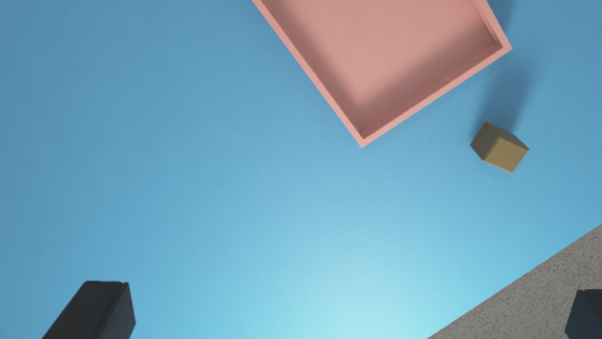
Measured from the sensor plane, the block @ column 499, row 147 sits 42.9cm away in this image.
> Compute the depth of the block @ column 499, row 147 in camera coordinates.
42.9cm.
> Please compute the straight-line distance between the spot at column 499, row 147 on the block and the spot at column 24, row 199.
Around 45.9cm.
